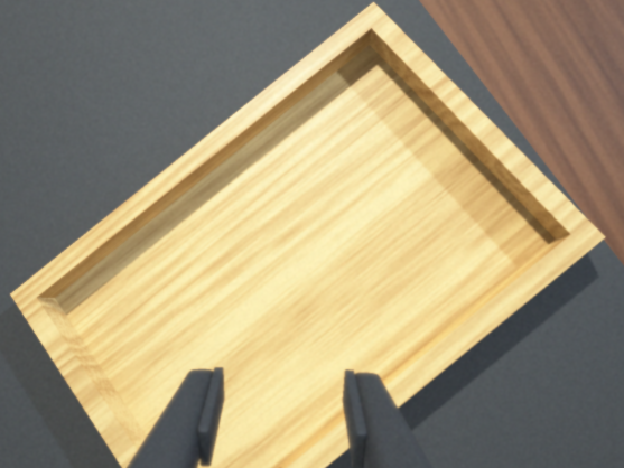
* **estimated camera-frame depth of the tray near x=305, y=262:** 0.161 m
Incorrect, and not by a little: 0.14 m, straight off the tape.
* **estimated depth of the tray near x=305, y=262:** 0.14 m
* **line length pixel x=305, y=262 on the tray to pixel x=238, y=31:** 0.087 m
